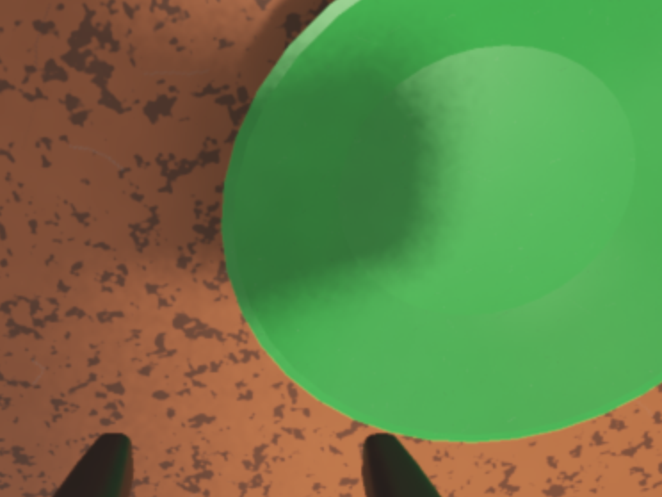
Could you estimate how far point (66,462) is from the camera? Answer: 10.6 inches
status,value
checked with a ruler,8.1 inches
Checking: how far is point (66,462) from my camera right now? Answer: 8.1 inches
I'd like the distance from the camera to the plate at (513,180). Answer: 6.9 inches
